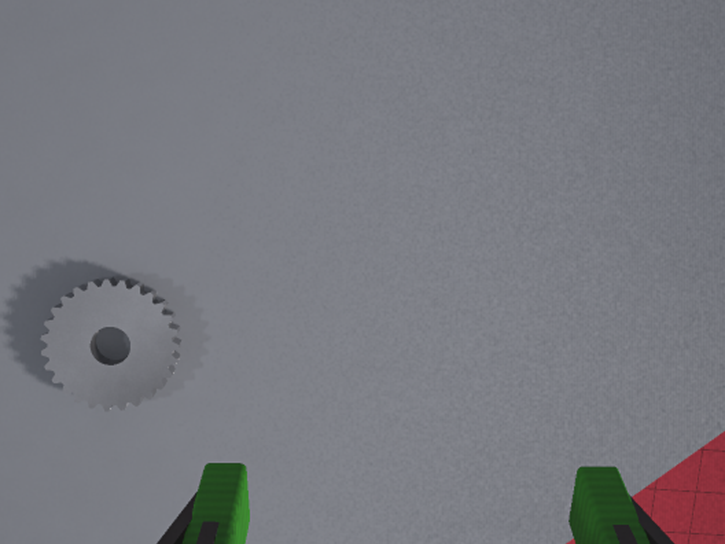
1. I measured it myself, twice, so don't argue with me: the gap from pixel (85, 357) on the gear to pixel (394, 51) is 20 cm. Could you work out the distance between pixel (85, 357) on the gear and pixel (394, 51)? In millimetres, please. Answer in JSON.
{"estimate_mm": 200}
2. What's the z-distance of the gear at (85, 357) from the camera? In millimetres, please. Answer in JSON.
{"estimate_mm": 357}
